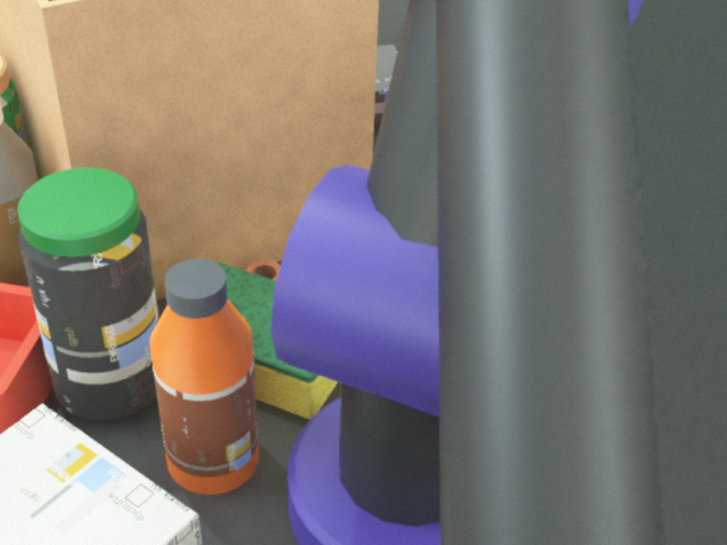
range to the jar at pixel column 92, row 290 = 22.3 inches
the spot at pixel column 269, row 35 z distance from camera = 25.1 inches
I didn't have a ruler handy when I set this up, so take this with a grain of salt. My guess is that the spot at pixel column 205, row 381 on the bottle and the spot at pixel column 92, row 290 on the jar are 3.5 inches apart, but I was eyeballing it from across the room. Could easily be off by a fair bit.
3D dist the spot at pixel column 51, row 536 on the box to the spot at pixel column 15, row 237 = 9.2 inches
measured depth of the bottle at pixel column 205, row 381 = 21.3 inches
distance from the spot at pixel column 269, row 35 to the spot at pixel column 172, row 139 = 3.3 inches
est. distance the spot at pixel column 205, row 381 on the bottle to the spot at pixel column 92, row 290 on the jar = 3.2 inches
